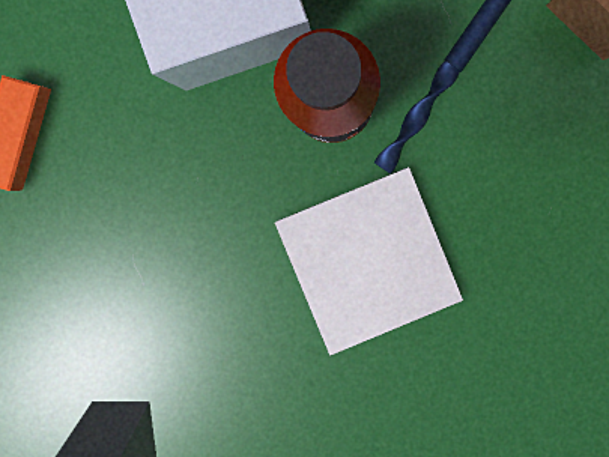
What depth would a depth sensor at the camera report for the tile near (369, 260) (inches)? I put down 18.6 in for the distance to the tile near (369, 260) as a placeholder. 13.6 in
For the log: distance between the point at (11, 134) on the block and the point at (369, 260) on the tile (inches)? 8.3 in
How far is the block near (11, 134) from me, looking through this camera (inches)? 13.6 in
